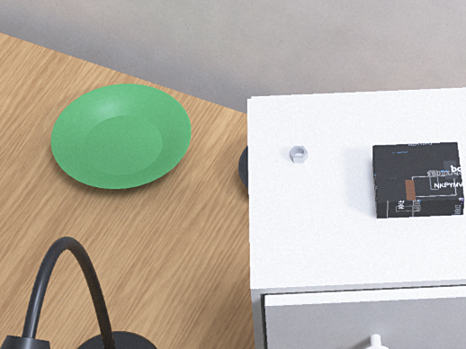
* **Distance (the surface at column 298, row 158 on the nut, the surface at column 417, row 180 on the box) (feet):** 0.4
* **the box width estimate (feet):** 0.3
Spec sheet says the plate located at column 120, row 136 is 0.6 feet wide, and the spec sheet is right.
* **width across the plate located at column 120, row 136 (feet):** 0.6
